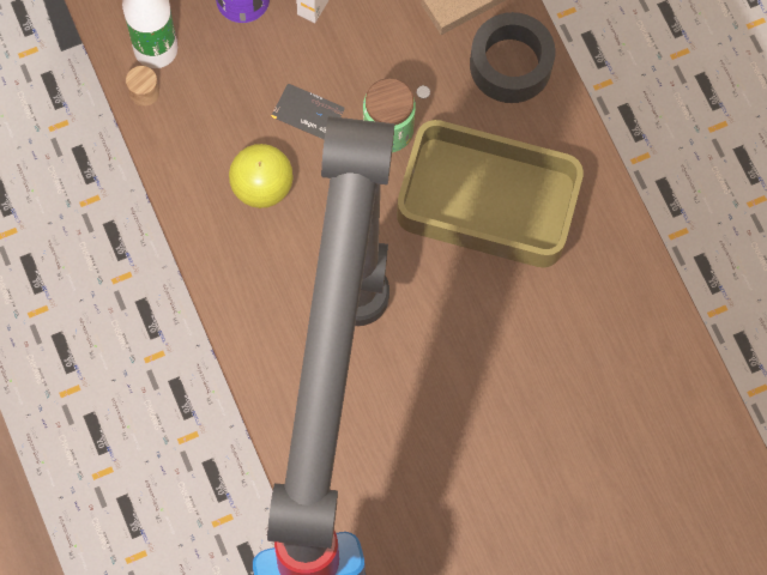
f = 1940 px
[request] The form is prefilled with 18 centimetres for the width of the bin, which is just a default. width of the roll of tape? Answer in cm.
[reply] 11
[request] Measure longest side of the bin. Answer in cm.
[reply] 22
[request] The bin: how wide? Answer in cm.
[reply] 15
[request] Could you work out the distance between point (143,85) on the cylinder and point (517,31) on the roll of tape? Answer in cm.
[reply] 51
